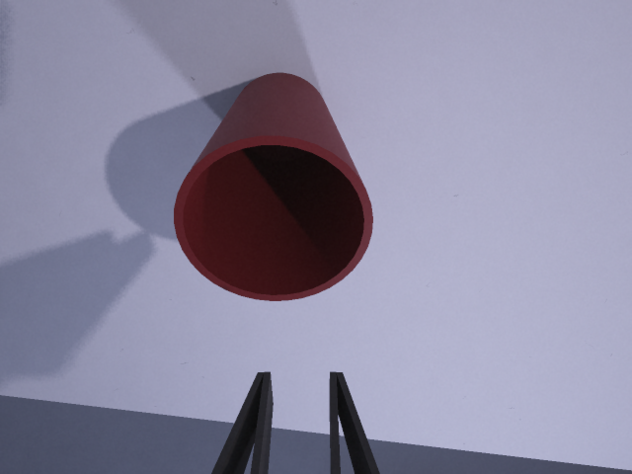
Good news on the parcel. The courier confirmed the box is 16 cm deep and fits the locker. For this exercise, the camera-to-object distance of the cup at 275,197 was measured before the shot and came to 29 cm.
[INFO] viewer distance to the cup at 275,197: 29 cm
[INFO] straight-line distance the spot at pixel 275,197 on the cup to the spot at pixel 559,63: 19 cm
